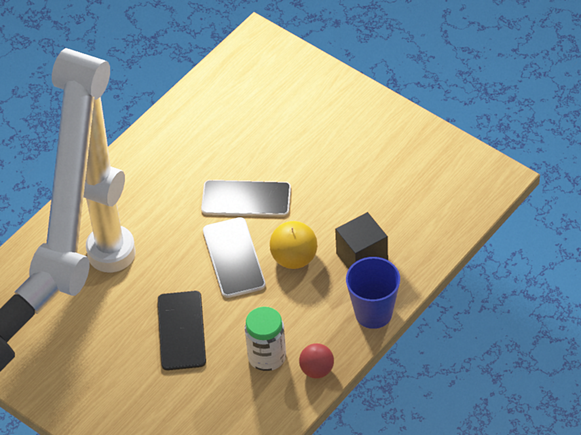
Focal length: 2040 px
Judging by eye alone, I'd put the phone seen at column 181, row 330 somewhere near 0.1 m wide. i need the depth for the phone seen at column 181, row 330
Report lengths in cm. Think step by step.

Real span ≈ 7.2 cm
Edges: (159, 332), (203, 328)
Apparent span = sqrt((203 - 159)^2 + (332 - 328)^2) = 44 px
Depth = focal length * real span / apparent span = 2040 * 7.2 / 44 = 333.8 cm
